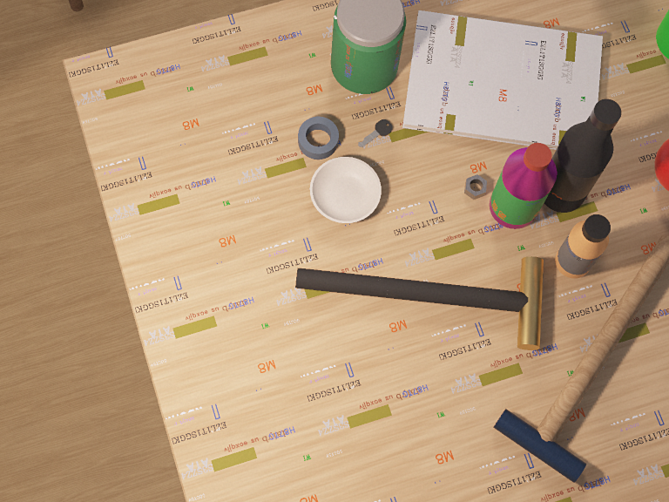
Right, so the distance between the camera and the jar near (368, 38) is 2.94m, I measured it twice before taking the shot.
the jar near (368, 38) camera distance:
2.94m
